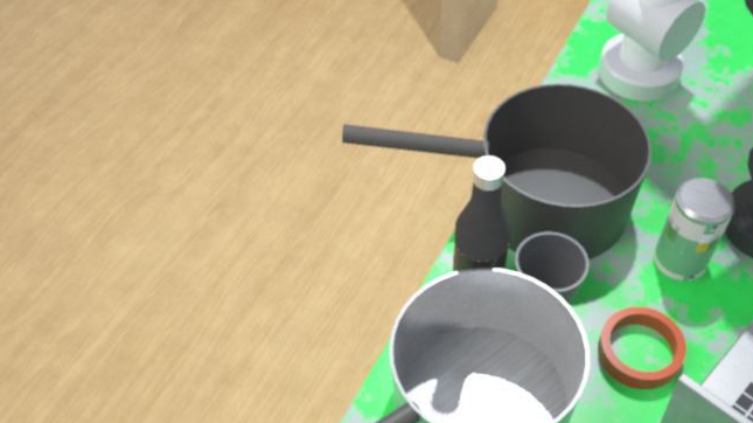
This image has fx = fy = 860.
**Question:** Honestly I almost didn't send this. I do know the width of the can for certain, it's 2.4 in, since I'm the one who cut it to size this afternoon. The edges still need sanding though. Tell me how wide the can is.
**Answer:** 2.4 in

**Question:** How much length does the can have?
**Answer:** approx. 5 in

